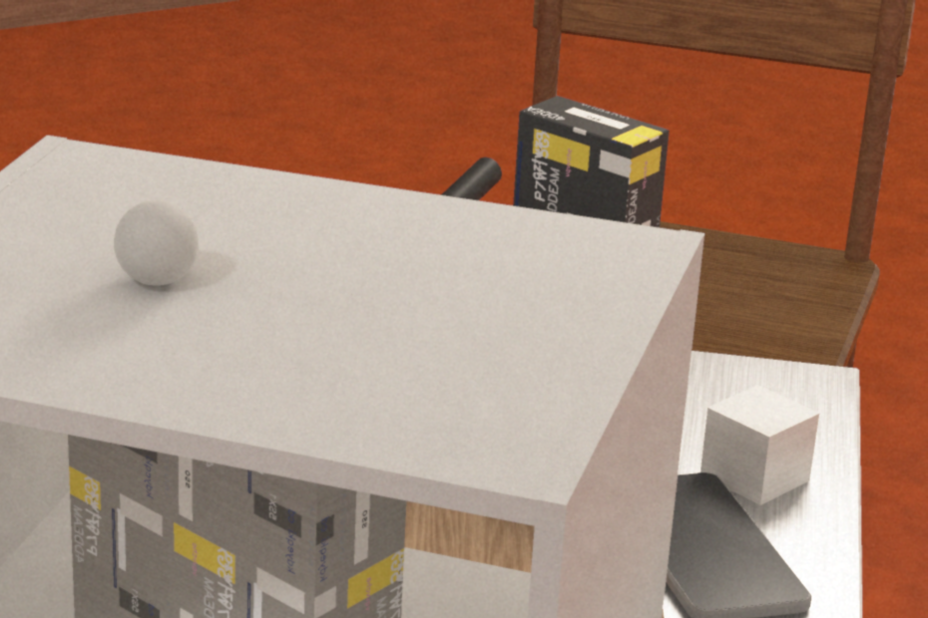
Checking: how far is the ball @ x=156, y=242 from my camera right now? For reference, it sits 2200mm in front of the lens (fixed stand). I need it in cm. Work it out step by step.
Distance from the camera ≈ 220.0 cm (as stated)
Answer: 220.0 cm
